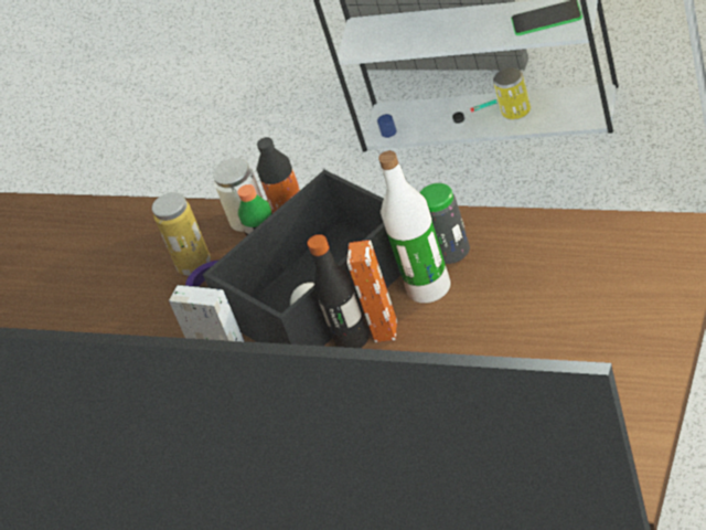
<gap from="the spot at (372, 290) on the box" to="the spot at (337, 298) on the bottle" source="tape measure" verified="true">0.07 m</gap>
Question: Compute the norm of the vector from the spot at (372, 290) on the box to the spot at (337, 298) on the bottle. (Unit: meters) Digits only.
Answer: 0.07

